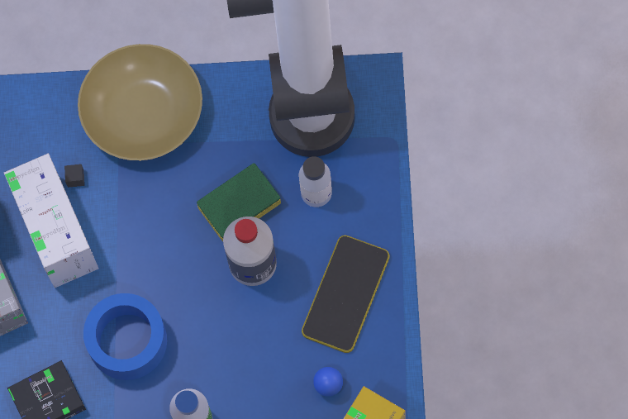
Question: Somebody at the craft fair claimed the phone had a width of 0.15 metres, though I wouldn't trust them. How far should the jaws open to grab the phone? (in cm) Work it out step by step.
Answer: Depth ≈ 286.8 cm
Endpoints: (319, 283), (371, 304)
Size in the image = √((371 - 319)² + (304 - 283)²) = 56 px
Focal length ≈ 2090 px
Real size = depth · size in the image / focal length = 286.8 · 56 / 2090 = 7.7 cm
